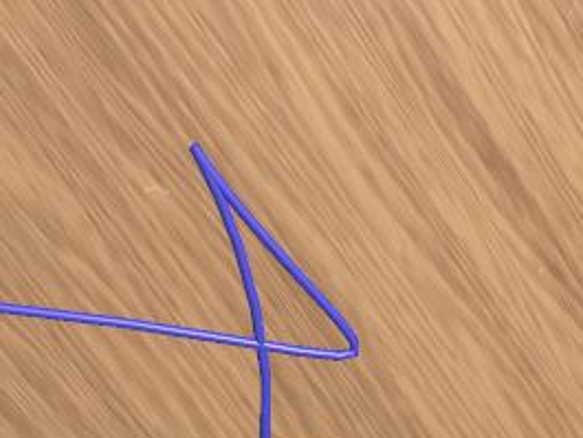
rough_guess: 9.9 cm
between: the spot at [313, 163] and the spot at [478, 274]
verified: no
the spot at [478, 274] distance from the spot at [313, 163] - 6.3 cm
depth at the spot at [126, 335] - 26.2 cm
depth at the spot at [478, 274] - 27.4 cm
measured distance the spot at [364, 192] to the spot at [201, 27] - 6.9 cm
